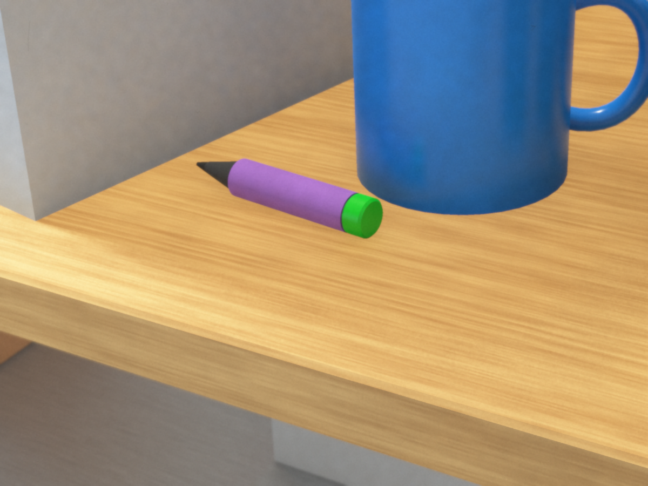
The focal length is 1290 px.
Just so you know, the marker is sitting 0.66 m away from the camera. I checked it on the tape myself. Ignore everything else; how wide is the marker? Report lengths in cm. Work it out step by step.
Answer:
Distance from the camera = 66.0 cm (as stated)
Opposite edges: (283, 211), (294, 173)
Apparent size = sqrt((294 - 283)^2 + (211 - 173)^2) = 40 px
Physical size = distance from the camera * apparent size / focal length = 66.0 * 40 / 1290 = 2.0 cm
